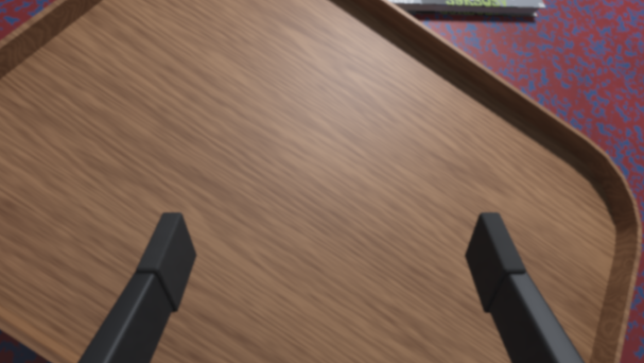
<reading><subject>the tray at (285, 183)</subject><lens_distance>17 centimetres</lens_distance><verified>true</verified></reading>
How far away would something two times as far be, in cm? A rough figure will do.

34 centimetres

